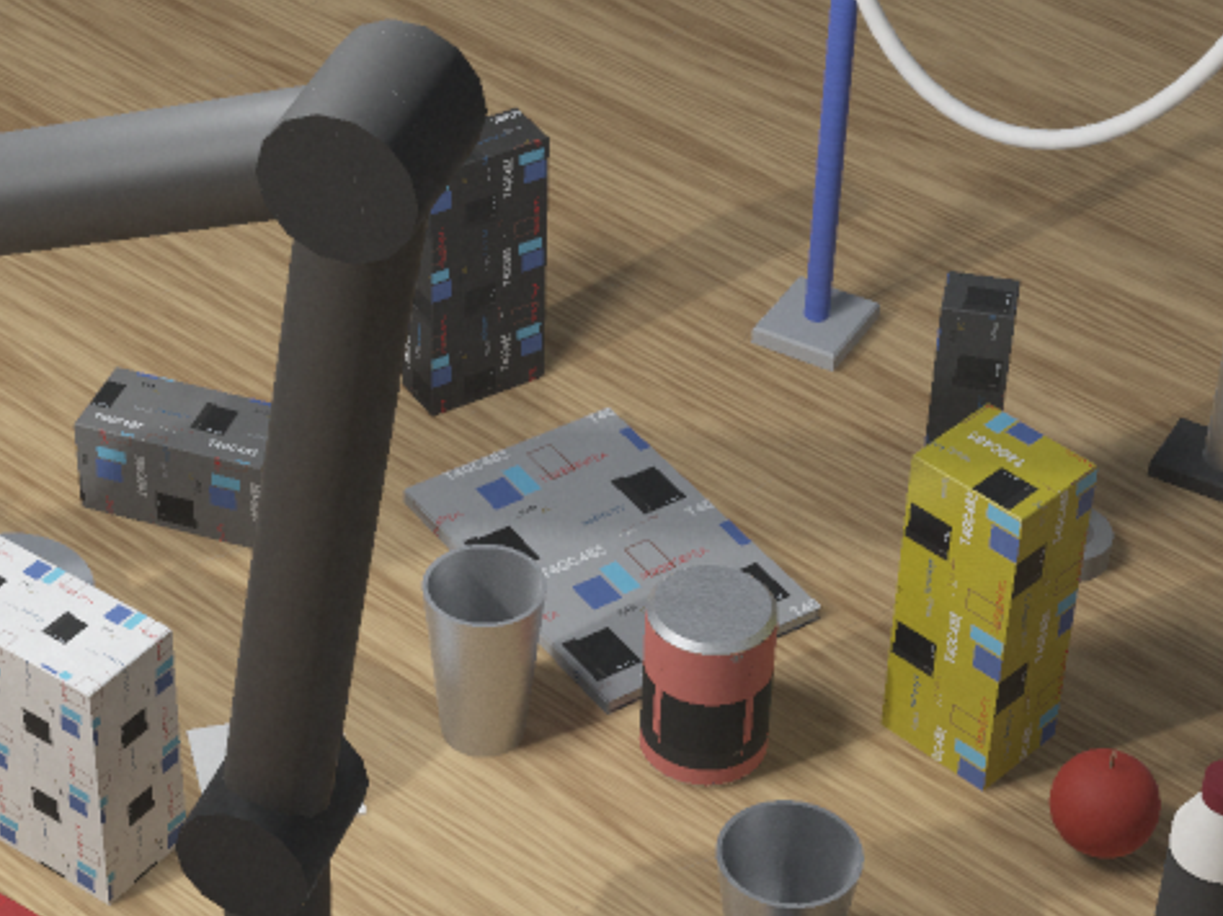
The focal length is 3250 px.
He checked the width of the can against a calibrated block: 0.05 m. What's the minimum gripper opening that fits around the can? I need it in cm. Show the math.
Physical size ≈ 5.0 cm (from the question)
Answer: 5.0 cm
